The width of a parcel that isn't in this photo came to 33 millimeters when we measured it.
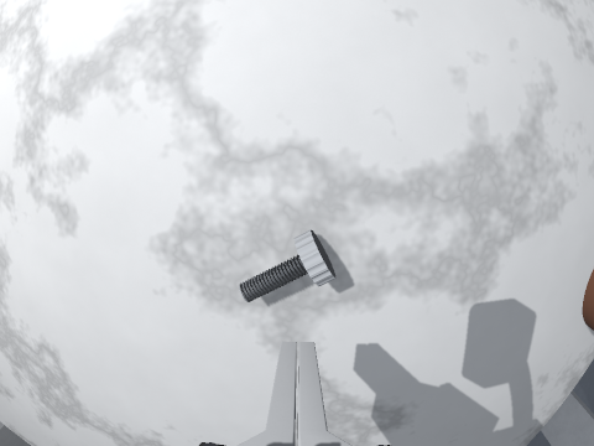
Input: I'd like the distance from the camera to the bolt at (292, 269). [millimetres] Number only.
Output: 160
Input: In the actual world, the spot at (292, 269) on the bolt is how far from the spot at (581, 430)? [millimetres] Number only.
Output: 1400
